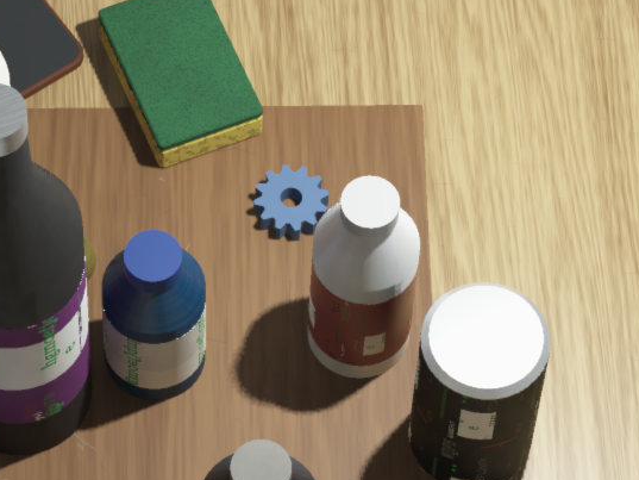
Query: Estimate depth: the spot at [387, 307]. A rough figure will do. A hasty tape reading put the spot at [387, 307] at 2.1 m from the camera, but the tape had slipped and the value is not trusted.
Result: 1.9 m.
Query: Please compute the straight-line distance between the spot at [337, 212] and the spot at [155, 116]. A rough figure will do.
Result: 0.2 m.
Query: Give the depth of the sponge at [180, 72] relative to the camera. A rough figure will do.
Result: 2 m.
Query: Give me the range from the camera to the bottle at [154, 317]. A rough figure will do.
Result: 1.9 m.
